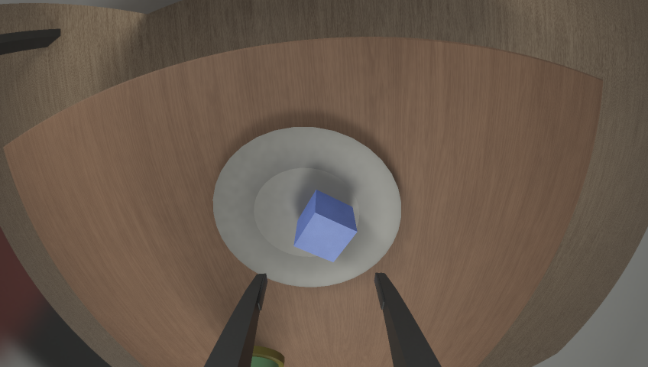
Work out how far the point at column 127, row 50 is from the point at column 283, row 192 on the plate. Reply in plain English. Roughly 109.7 cm in a straight line.
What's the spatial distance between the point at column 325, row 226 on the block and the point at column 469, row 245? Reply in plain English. About 20.7 cm apart.
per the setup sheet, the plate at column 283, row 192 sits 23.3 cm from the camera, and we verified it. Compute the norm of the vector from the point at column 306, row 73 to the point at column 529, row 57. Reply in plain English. I get 22.5 cm.
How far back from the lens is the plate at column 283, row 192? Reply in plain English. It's 23.3 cm away.
